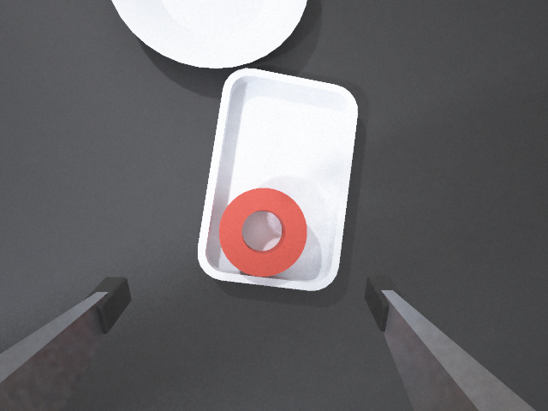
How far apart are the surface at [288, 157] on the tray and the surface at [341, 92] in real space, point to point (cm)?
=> 6.7
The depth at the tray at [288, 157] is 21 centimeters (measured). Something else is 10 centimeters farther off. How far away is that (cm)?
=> 31
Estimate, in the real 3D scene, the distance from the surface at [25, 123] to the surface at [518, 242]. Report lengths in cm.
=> 39.4
